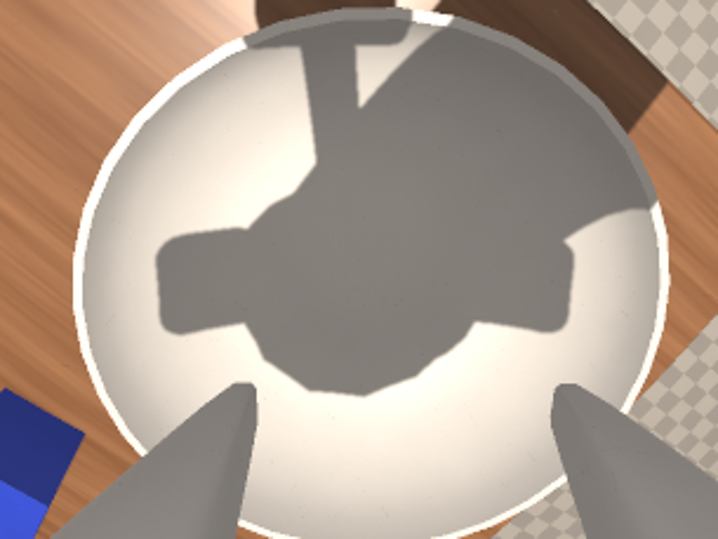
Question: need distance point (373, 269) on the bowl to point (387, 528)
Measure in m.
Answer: around 0.091 m

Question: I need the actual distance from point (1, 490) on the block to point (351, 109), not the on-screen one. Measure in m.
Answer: around 0.182 m

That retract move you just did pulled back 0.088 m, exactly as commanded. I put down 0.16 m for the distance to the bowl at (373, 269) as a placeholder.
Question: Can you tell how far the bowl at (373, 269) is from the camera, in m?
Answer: around 0.249 m

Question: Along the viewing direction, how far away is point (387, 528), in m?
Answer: around 0.243 m

